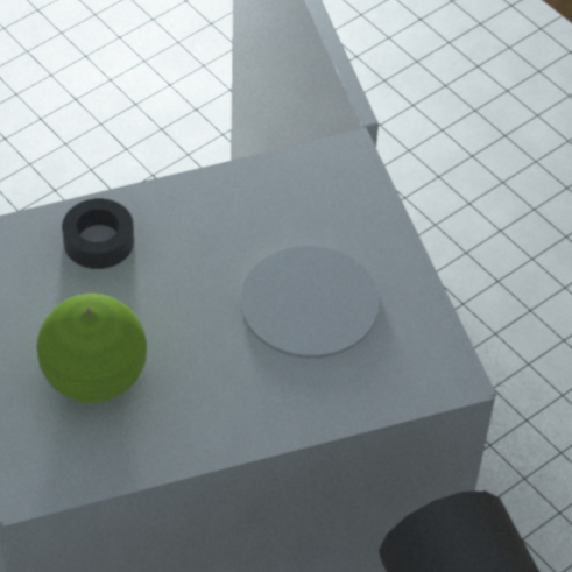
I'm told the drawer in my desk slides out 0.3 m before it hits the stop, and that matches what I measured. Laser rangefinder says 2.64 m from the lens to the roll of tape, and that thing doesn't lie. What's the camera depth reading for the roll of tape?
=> 2.64 m
